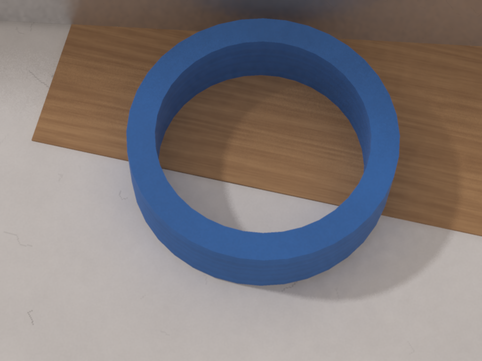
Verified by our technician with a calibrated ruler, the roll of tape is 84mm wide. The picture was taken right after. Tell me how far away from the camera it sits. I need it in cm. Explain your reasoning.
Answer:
True span: about 8.4 cm (as stated)
Edge pixels: (128, 159), (399, 144)
Apparent span = sqrt((399 - 128)^2 + (159 - 144)^2) = 271 px
Focal length: about 1180 px
Distance from the camera = focal length * true span / apparent span = 1180 * 8.4 / 271 = 36.6 cm
